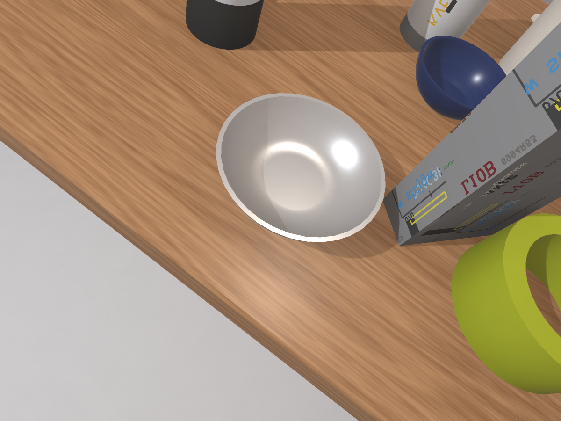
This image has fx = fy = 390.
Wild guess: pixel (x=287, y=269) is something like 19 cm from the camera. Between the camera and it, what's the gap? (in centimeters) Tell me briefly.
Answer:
The range from the camera to pixel (x=287, y=269) is 24.1 cm.
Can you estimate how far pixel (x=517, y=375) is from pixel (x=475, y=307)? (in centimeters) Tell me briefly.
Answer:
Measured in 3D, the distance from pixel (x=475, y=307) to pixel (x=517, y=375) is 4.5 cm.
